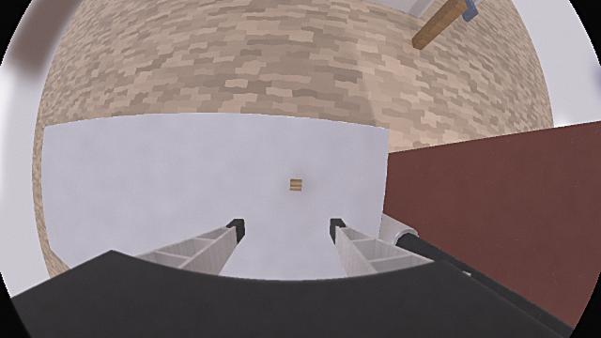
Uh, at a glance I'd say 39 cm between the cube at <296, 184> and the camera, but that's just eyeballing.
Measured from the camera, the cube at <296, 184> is 42.1 cm away.
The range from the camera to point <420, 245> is 35.1 cm.
